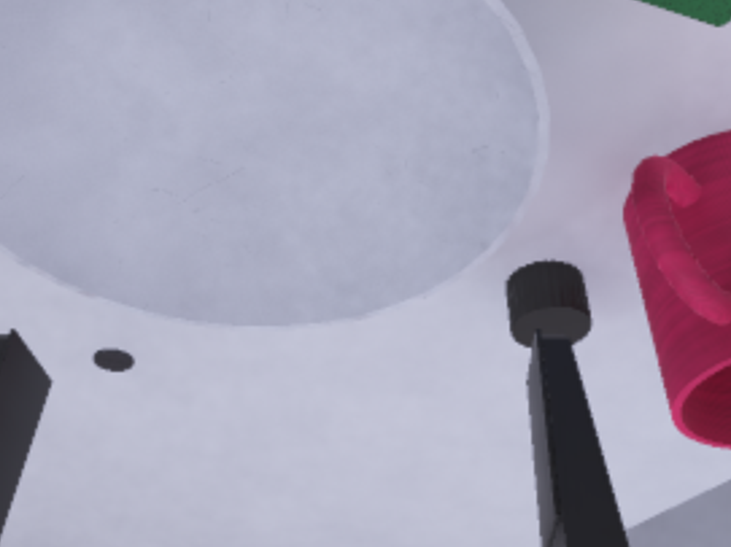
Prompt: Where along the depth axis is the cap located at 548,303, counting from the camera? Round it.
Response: Estimated at 32cm.

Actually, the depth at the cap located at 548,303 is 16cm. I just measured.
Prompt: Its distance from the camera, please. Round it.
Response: That's 16cm.

